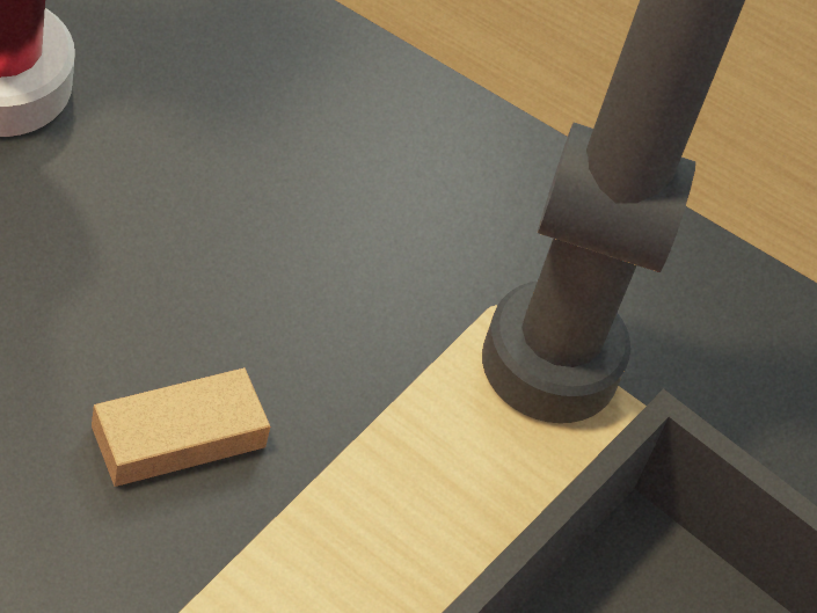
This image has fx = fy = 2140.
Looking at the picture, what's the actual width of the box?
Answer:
Just about 4.4 cm.
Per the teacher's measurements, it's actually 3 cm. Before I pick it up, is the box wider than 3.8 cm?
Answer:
no
